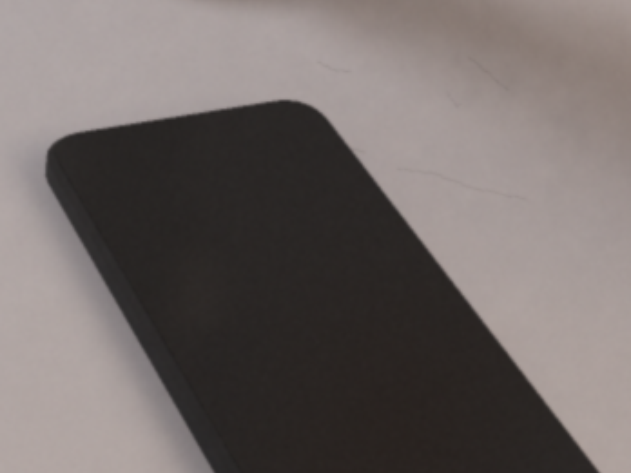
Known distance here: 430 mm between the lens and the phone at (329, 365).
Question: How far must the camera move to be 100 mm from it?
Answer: That comes to 330 mm.

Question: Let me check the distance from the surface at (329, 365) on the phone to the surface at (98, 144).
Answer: I get 95 mm.

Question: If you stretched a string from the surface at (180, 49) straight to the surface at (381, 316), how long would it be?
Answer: I get 128 mm.

